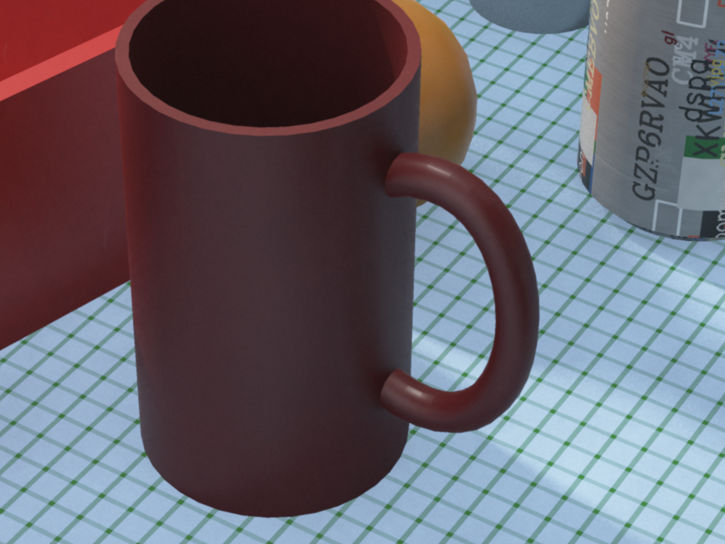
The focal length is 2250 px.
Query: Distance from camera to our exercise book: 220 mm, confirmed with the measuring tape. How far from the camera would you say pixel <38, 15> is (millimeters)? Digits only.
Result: 639
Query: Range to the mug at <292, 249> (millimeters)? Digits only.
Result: 490
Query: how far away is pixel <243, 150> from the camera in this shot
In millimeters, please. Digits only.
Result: 474
